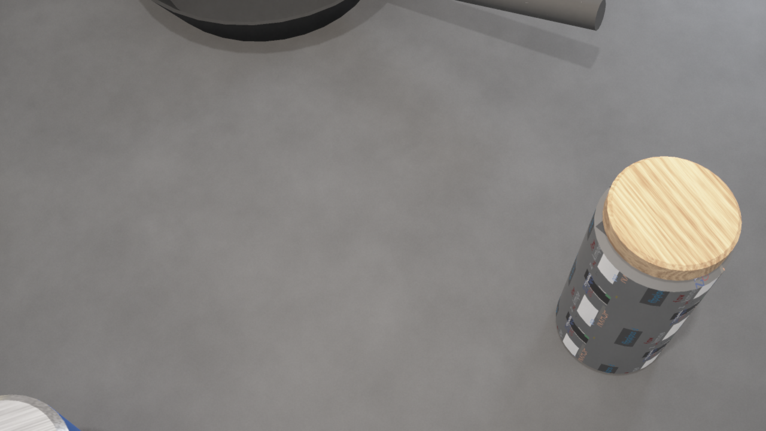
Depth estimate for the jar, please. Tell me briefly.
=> 15.4 inches or so.
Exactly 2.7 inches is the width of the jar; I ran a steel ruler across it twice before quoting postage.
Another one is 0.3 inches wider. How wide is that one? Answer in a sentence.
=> Going by the figure you gave, it's 3 inches.
